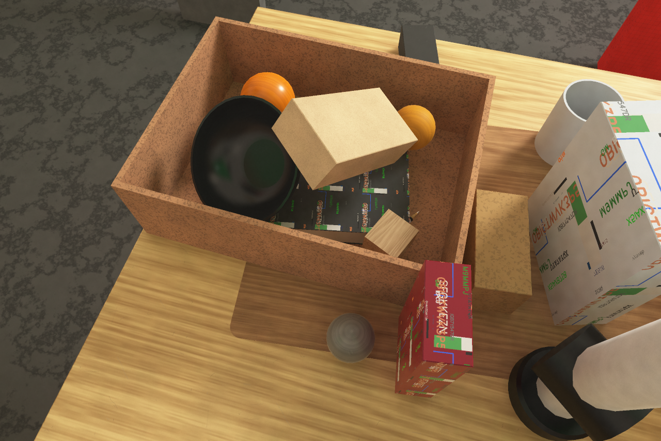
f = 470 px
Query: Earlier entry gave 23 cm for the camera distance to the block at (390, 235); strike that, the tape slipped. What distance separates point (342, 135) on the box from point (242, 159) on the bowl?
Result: 18.3 cm.
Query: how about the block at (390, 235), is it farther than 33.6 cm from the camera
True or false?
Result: True.
